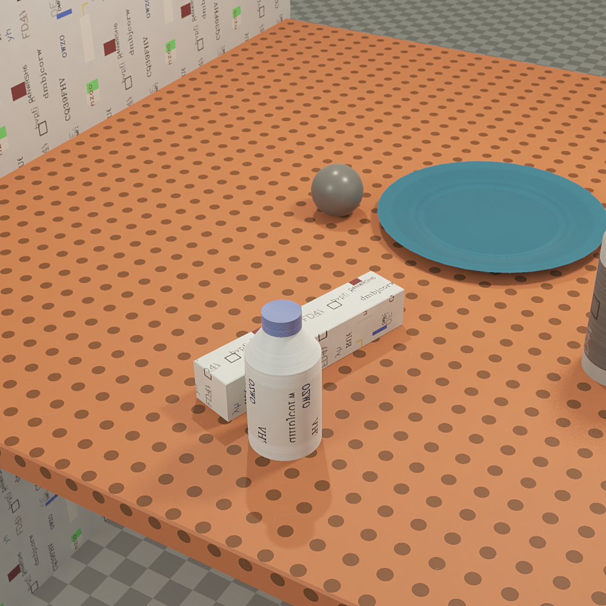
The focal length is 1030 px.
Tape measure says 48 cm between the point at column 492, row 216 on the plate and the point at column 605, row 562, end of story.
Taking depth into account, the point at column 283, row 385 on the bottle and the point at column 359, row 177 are 39.8 cm apart.
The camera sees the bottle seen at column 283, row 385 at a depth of 75.8 cm.
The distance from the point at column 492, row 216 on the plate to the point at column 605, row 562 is 48 cm.
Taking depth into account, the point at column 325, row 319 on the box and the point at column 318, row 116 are 52.1 cm apart.
